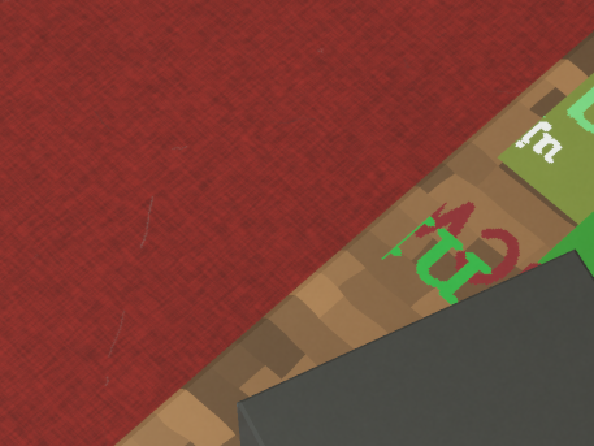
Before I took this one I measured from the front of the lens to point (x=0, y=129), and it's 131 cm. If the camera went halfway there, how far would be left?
65.5 cm

